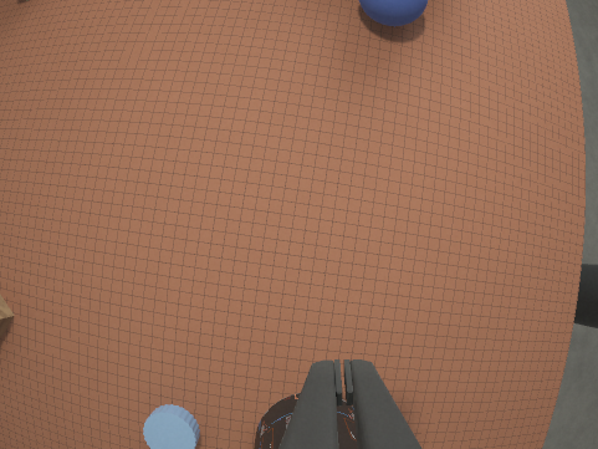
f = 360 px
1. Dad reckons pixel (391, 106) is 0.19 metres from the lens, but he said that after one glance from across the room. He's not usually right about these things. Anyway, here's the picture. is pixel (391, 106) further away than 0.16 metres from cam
Yes
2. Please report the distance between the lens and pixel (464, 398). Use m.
0.22
